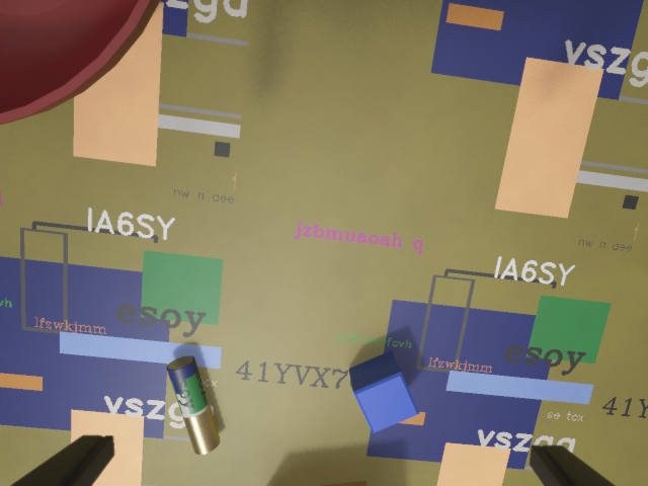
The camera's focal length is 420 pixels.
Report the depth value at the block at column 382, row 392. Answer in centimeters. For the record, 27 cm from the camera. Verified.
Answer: That's 27 centimetres.
